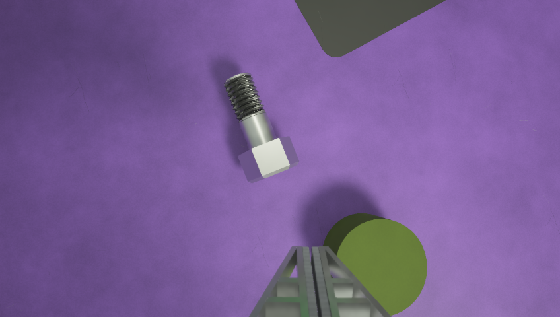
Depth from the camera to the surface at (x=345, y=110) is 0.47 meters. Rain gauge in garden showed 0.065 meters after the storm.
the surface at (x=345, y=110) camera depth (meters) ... 0.47
